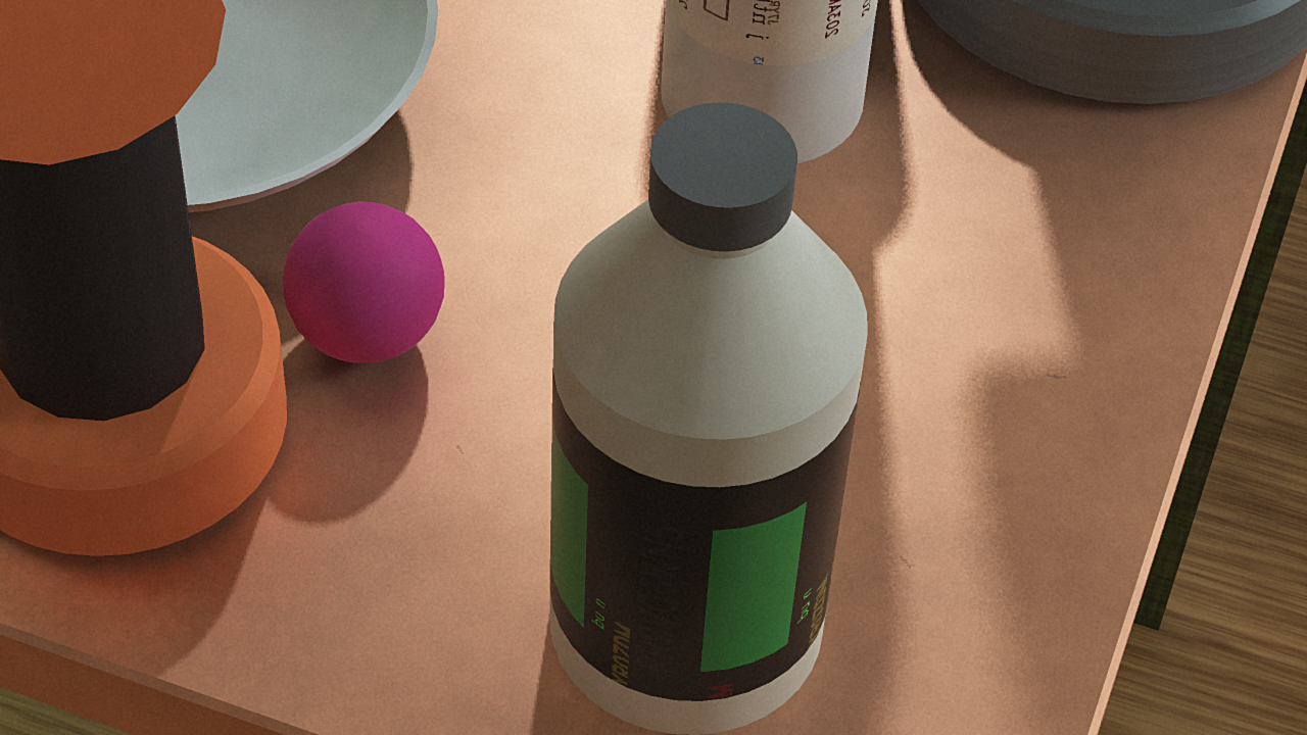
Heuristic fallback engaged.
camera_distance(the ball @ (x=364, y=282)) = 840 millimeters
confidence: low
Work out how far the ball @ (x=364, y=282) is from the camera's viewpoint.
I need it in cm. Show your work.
Physical span ≈ 4.2 cm
Edges: (282, 282), (443, 282)
Apparent span = 443 − 282 = 161 px
Focal length ≈ 2700 px
Depth = focal length × physical span / apparent span = 2700 × 4.2 / 161 = 70.4 cm
